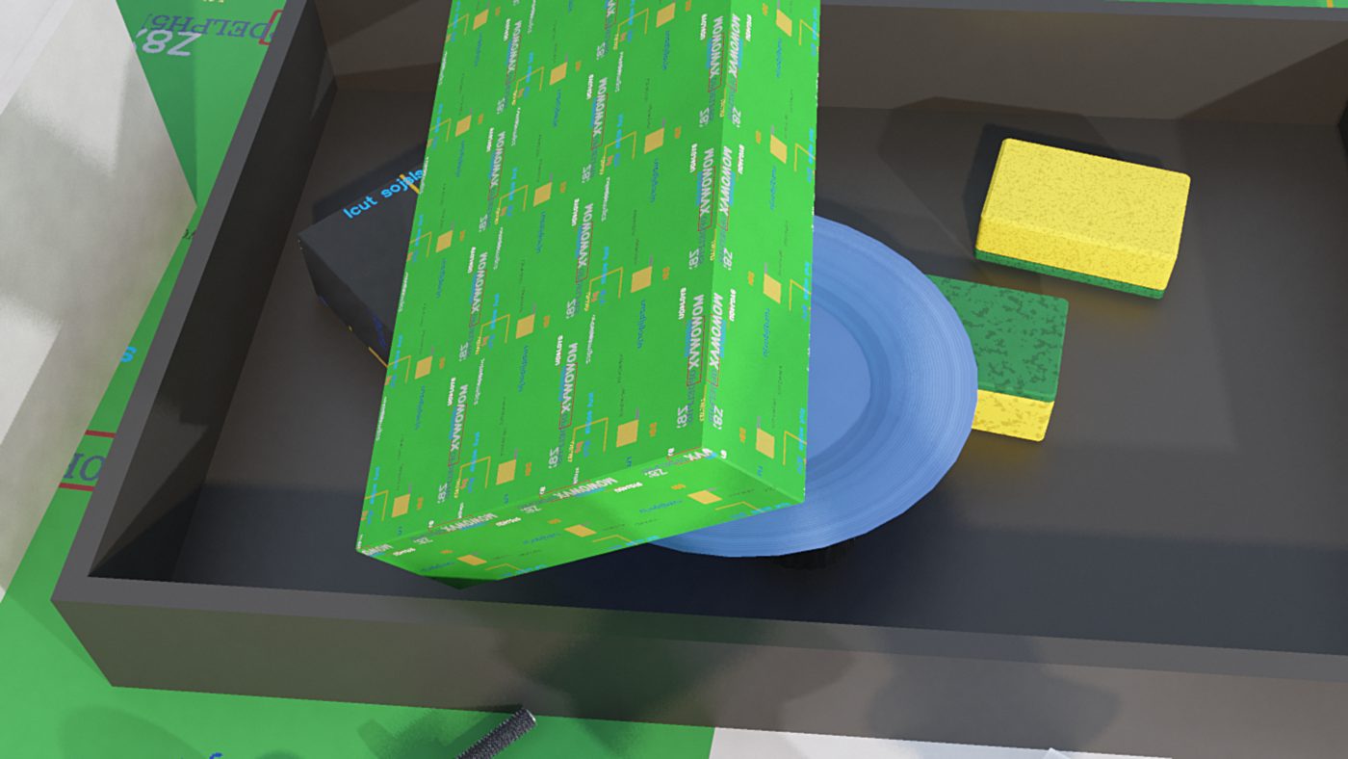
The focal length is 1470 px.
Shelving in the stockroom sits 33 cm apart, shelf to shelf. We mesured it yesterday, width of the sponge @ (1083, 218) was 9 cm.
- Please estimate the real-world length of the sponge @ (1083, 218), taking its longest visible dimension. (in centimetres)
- 13 cm.
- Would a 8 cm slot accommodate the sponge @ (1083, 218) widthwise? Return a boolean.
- false
